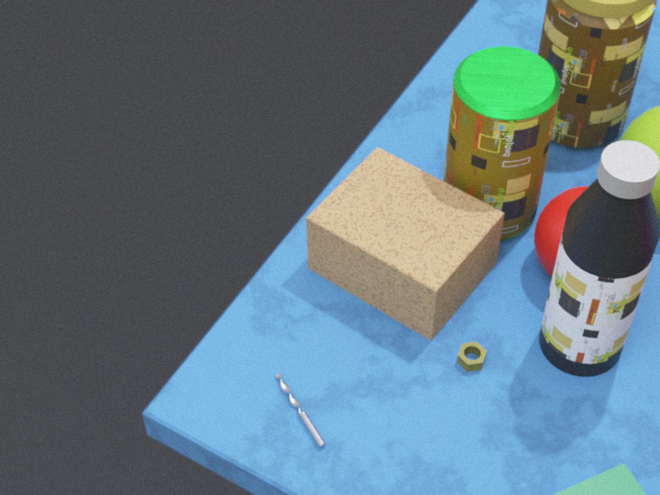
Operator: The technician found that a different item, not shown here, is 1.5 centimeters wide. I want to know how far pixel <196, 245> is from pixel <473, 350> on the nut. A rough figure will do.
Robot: 110 centimeters.
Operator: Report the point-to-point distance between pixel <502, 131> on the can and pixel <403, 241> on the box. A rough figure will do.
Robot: 9 centimeters.
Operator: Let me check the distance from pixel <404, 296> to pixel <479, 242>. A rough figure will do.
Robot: 6 centimeters.
